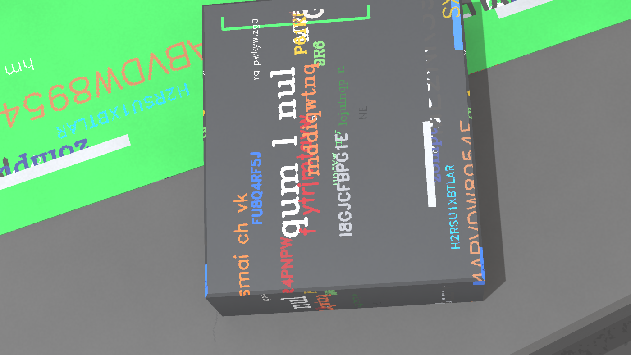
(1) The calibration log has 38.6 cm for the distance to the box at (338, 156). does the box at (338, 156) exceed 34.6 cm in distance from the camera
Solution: yes
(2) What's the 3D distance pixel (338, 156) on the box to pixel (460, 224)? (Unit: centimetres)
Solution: 4.4 cm
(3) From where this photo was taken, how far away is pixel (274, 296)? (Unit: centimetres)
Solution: 37.9 cm
